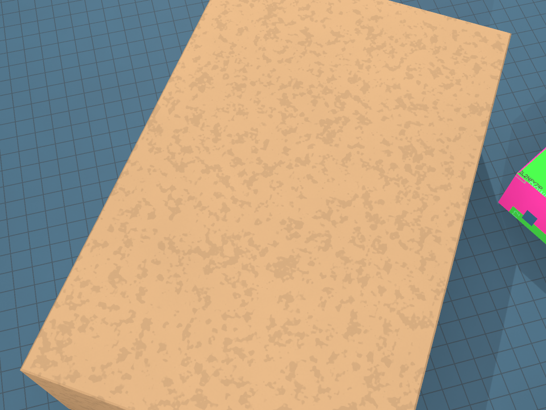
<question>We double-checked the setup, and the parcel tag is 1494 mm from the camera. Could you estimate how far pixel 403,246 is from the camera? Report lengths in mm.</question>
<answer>Its depth is about 321 mm.</answer>
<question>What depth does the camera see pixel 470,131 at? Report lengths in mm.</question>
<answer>The camera is 348 mm from pixel 470,131.</answer>
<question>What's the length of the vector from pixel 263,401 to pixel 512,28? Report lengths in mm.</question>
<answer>Roughly 326 mm.</answer>
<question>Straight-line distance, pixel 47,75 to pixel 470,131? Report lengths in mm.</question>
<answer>Approximately 273 mm.</answer>
